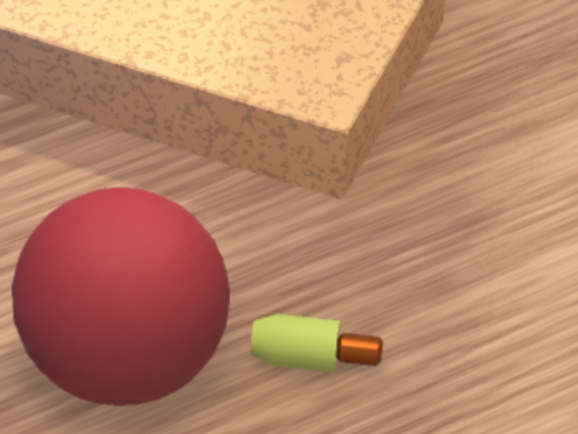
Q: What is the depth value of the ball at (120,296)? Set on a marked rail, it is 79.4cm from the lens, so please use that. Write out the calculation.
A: Distance from the camera ≈ 79.4 cm (as stated)
No estimate is needed, so the answer is 79.4 cm.
